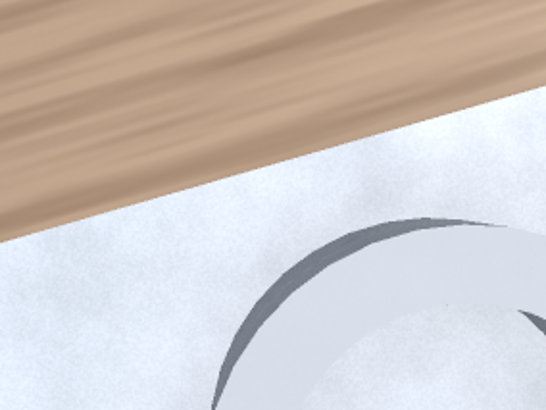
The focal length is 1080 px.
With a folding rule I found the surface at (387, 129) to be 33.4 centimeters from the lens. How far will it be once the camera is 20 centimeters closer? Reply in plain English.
It works out to 13.4 centimeters.
